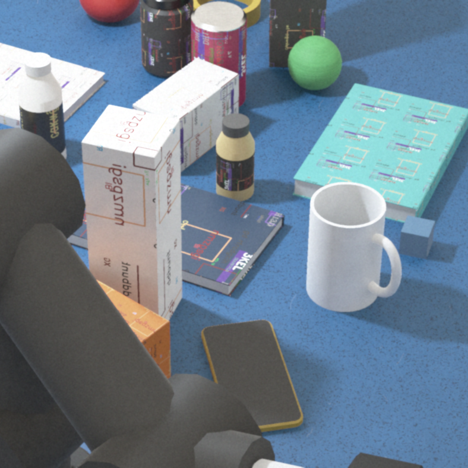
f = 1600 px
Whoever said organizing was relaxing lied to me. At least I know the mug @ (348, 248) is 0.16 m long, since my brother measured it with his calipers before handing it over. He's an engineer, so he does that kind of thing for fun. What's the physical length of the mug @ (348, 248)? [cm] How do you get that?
True size = 16.0 cm (your figure)
There's nothing to calculate: the length is 16.0 cm.
